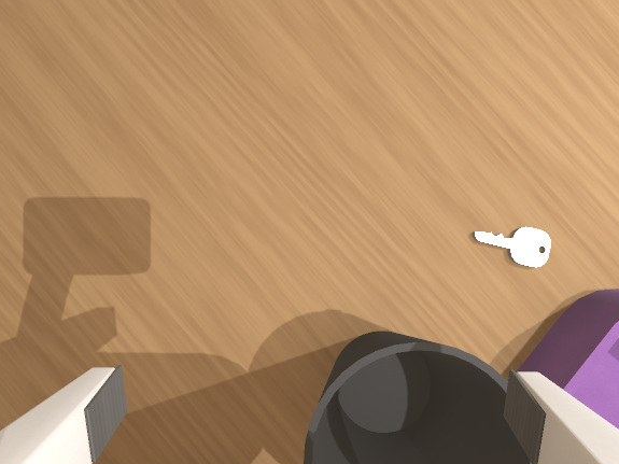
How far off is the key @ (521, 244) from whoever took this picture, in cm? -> 25.9 cm
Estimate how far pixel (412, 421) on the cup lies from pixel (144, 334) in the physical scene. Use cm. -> 16.3 cm
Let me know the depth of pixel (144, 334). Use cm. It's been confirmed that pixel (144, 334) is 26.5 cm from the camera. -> 26.5 cm
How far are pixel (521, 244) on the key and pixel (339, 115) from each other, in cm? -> 13.1 cm
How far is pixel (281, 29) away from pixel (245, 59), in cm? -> 2.8 cm
